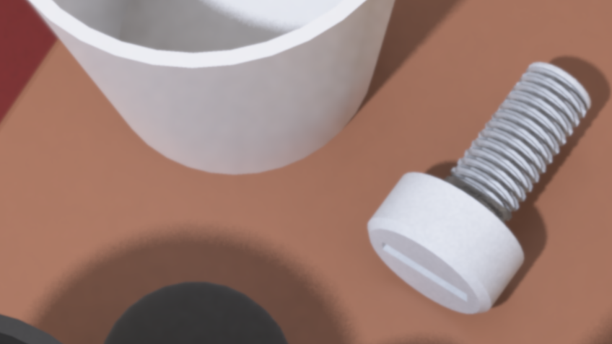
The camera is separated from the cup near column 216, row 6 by 518 millimeters.
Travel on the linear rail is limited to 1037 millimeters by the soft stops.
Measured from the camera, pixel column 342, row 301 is 491 millimeters away.
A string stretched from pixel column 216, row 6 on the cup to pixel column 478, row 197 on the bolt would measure 82 millimeters.
